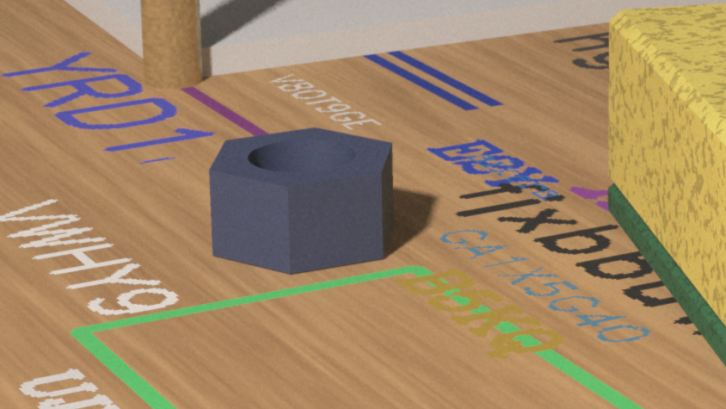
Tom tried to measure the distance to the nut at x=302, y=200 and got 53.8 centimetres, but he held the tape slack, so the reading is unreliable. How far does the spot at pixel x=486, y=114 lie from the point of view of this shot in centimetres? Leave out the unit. 61
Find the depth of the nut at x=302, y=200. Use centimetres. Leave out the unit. 51.2
